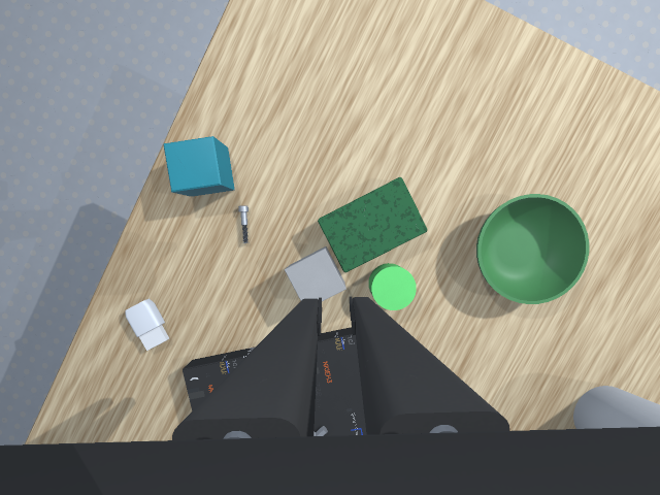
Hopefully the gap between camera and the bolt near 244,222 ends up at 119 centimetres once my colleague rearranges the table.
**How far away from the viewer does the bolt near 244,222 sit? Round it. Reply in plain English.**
Close to 32 centimetres.

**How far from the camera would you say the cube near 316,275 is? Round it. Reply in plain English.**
29 centimetres or so.

